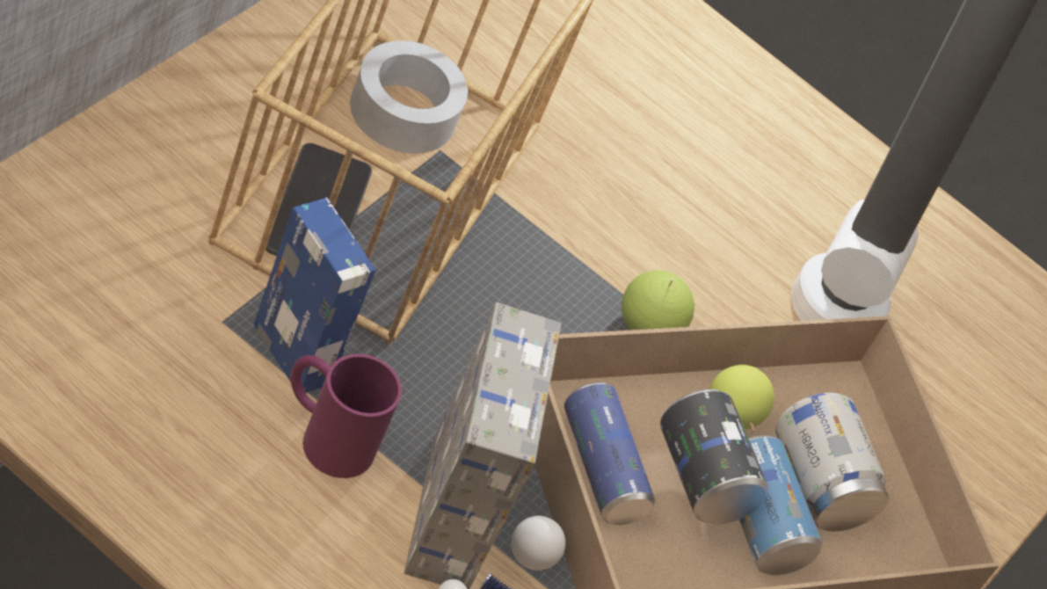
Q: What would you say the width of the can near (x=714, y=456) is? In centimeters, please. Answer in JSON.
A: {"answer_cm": 7}
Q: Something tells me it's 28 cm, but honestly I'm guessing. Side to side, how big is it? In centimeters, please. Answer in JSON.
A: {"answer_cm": 7}
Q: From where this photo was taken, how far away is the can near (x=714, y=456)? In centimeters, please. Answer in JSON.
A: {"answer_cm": 228}
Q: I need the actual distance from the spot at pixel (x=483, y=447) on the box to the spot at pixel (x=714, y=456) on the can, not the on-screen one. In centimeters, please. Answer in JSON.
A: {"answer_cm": 30}
